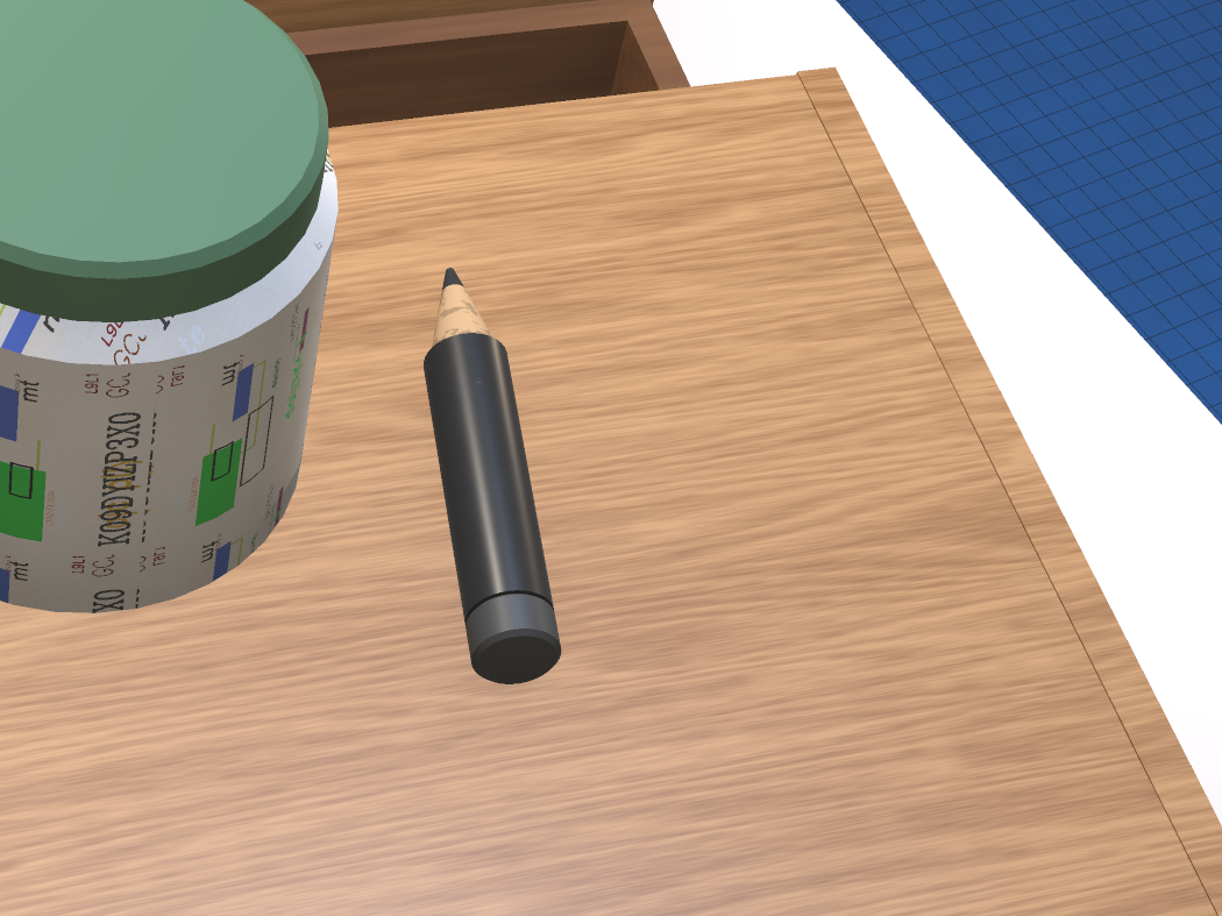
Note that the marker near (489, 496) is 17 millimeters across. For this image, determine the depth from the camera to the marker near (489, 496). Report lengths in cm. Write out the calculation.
Real size ~ 1.7 cm (from the question)
Opposite edges: (442, 483), (528, 467)
Size in pixels = sqrt((528 - 442)**2 + (483 - 467)**2) = 87 px
Focal length ~ 3430 px
Distance from the camera = focal length * real size / size in pixels = 3430 * 1.7 / 87 = 67.0 cm
